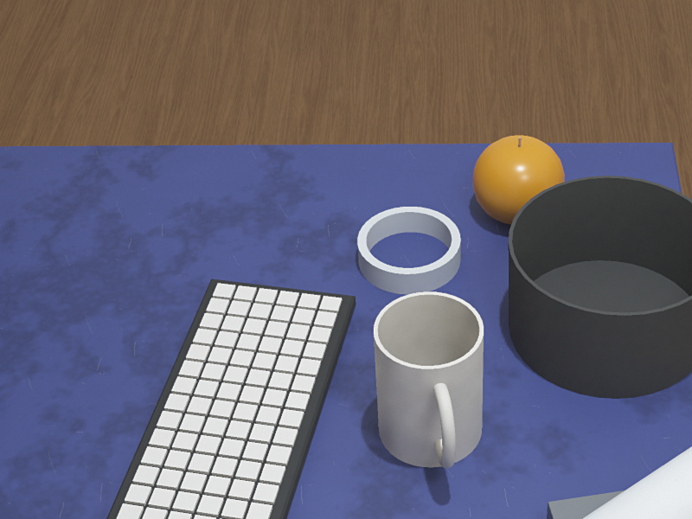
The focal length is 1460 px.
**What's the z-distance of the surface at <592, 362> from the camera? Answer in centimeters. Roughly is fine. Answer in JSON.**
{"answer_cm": 114}

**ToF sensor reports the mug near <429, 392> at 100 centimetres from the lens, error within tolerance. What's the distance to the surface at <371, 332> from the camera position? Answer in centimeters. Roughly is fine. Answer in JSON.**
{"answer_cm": 116}

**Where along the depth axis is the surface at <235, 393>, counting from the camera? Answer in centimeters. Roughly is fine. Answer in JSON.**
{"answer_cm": 110}

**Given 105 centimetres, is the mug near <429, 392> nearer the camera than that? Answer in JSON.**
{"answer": true}

